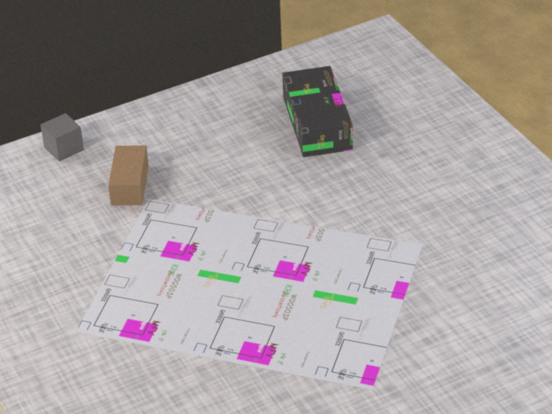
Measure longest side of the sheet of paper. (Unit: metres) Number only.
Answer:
0.3
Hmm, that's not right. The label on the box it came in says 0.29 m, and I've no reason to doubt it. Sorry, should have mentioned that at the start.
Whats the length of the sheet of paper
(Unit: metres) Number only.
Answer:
0.29
